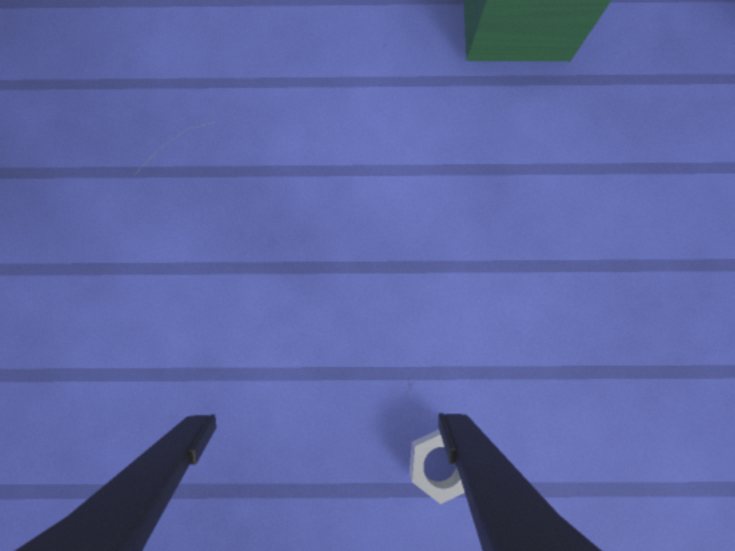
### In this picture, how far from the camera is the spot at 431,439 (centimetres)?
around 14.8 centimeters

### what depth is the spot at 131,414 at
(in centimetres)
around 15.8 centimeters

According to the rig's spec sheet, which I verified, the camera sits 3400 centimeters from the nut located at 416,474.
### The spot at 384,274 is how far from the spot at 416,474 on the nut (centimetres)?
around 7 centimeters

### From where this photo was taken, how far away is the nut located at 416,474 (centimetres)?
About 14.6 centimeters, going by the photo. Is 3400 centimeters a typo?

